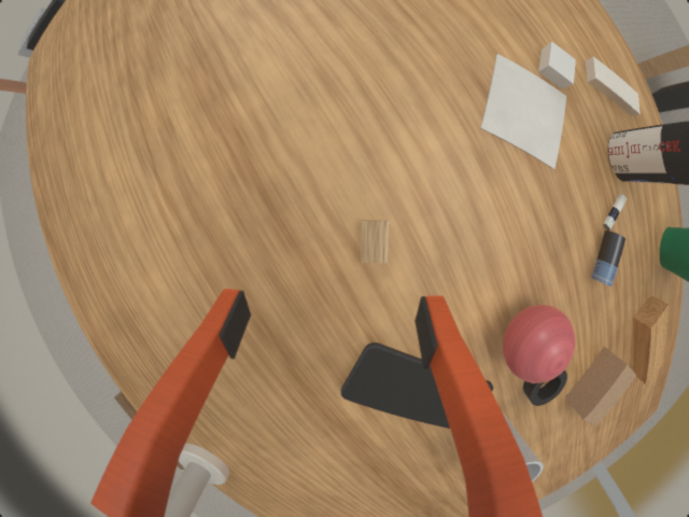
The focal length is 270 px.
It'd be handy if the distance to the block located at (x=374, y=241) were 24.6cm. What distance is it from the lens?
19cm.
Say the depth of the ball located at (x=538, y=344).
15.1cm.
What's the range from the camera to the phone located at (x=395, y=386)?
22.1cm.
